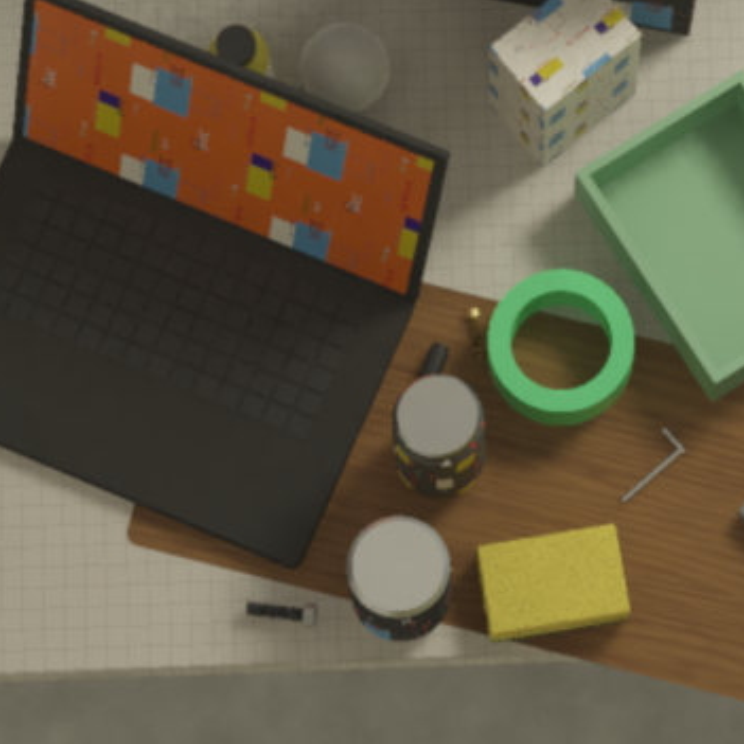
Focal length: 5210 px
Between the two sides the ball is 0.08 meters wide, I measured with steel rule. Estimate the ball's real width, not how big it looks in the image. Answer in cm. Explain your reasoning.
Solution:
Physical size ≈ 8.0 cm (from the question)
No estimate is needed, so the answer is 8.0 cm.
